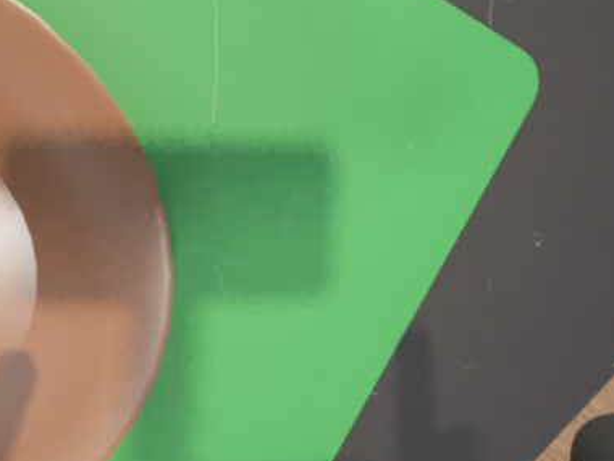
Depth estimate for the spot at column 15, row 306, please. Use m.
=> 0.211 meters
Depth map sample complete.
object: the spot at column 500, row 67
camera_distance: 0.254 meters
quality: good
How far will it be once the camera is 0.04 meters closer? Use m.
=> 0.214 meters
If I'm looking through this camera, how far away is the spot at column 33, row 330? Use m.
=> 0.219 meters
